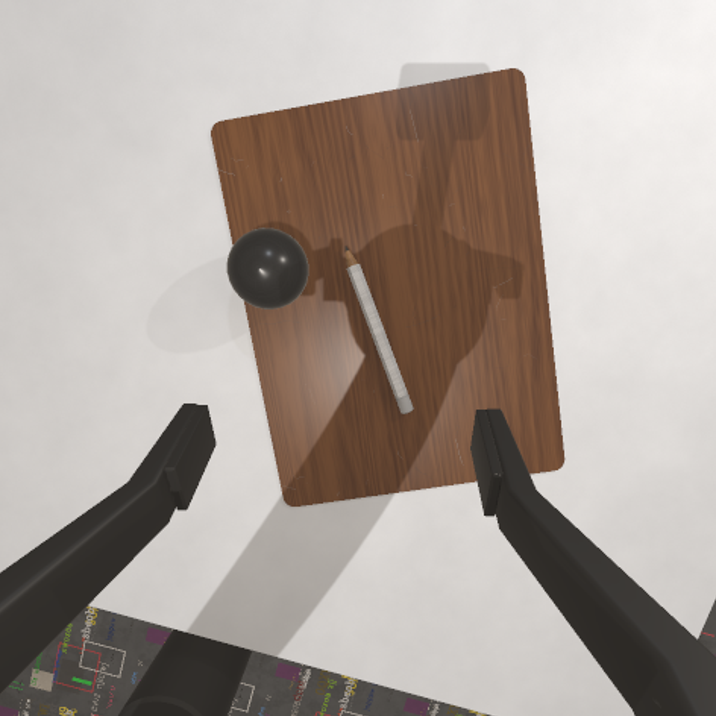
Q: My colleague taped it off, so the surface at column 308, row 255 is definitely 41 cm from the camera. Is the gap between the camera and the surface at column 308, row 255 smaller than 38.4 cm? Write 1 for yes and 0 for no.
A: 0
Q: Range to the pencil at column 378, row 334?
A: Approximately 40.4 cm.
